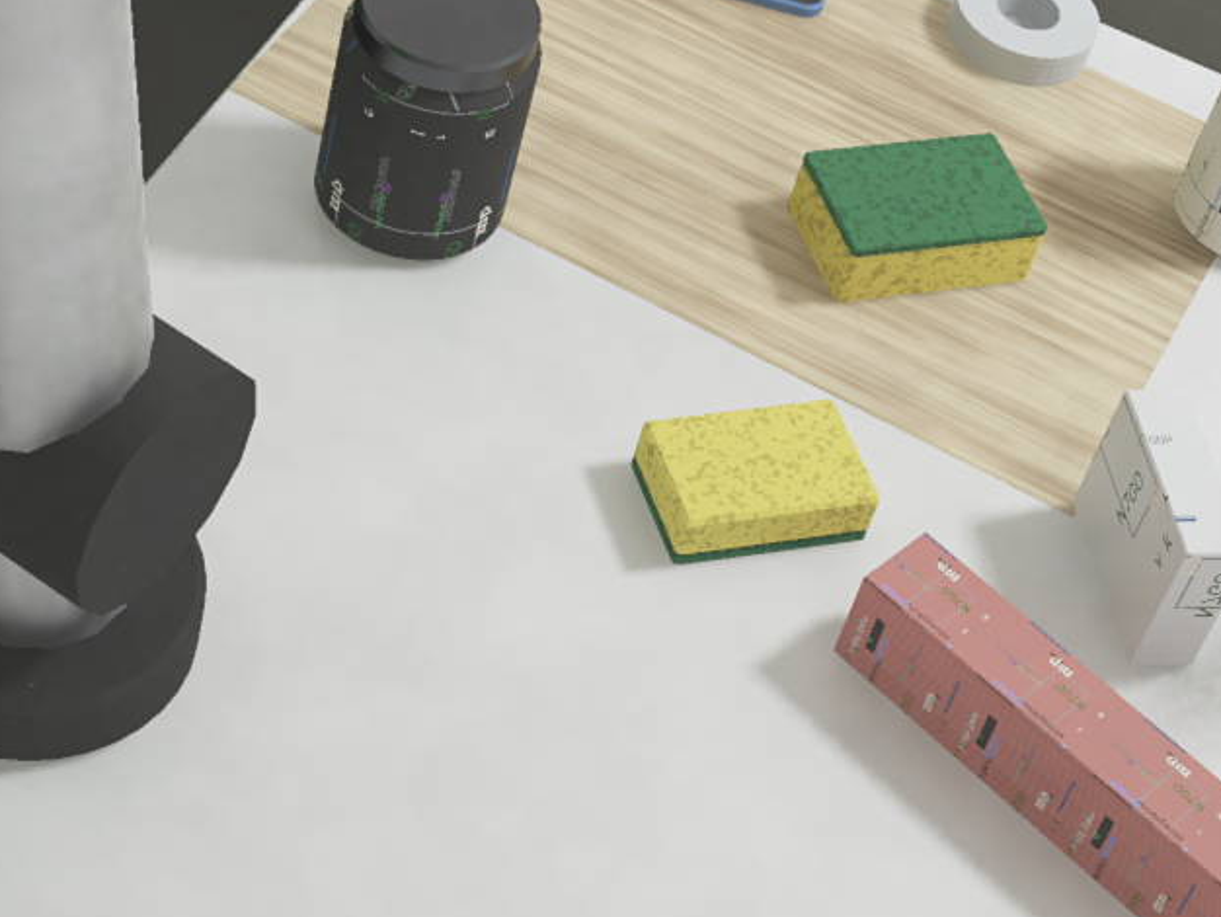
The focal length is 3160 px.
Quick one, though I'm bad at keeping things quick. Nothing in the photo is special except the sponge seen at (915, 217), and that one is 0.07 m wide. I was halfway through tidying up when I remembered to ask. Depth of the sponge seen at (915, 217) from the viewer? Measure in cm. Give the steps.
Physical size ≈ 7.0 cm (from the question)
Edges: (908, 141), (926, 292)
Apparent size = √((926 - 908)² + (292 - 141)²) = 152 px
Depth = focal length · physical size / apparent size = 3160 · 7.0 / 152 = 145.5 cm
